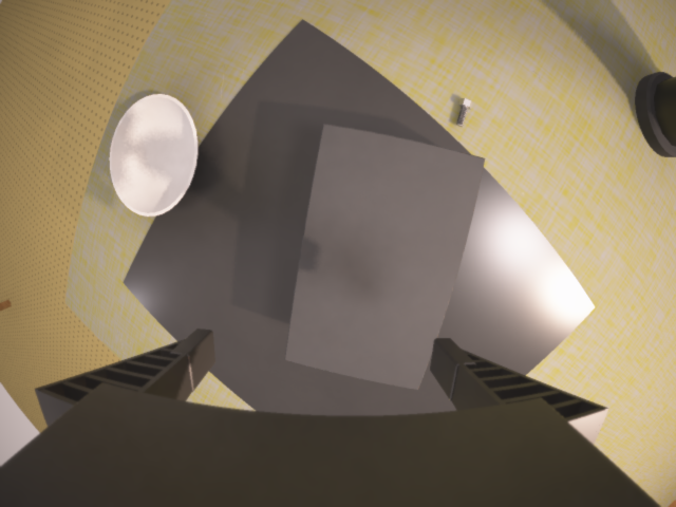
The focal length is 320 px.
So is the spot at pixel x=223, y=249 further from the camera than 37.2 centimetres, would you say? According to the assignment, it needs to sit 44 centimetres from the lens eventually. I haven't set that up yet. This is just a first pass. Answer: no
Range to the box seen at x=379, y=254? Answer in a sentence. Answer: The depth at the box seen at x=379, y=254 is 20.7 centimetres.
